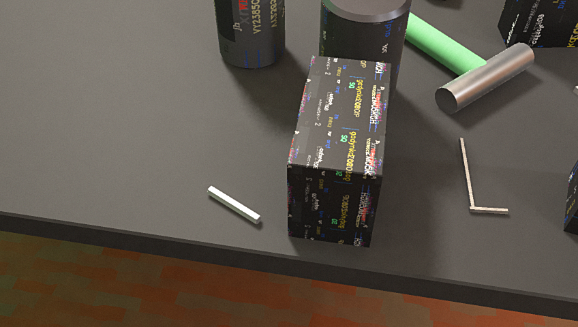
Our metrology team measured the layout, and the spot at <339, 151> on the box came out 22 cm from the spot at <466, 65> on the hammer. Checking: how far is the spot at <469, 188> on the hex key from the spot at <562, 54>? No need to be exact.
The 3D distance between the spot at <469, 188> on the hex key and the spot at <562, 54> comes to 22 cm.
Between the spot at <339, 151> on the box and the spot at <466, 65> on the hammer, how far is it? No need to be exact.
The Euclidean distance from the spot at <466, 65> on the hammer to the spot at <339, 151> on the box measures 22 cm.
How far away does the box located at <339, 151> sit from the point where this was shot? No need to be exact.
The camera sees the box located at <339, 151> at a depth of 36 cm.
